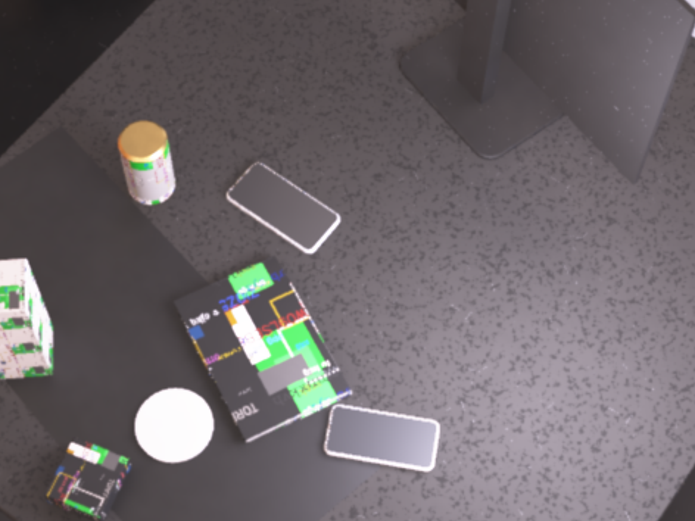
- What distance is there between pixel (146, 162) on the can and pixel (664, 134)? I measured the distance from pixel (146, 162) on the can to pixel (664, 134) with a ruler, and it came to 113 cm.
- 113 cm
